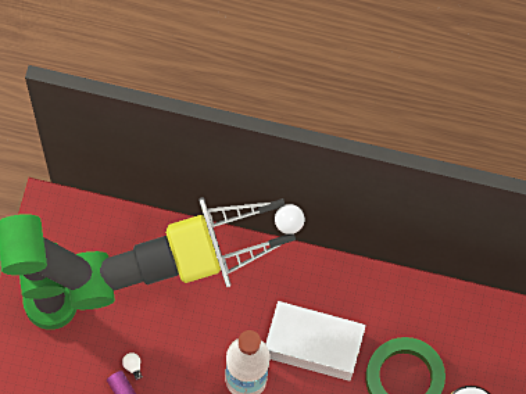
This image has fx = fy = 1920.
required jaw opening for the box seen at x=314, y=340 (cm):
8
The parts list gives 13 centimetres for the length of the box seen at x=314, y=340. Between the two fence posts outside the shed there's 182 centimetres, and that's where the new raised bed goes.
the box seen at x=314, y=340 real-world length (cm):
13
